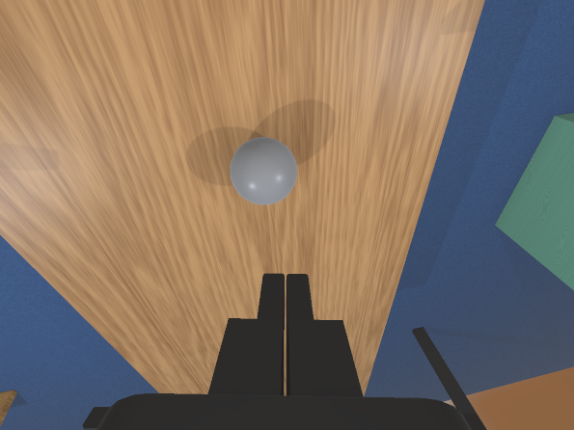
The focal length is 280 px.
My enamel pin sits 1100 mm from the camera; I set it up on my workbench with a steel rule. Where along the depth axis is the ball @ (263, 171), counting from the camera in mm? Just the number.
241
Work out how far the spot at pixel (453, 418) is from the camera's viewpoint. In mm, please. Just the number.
70
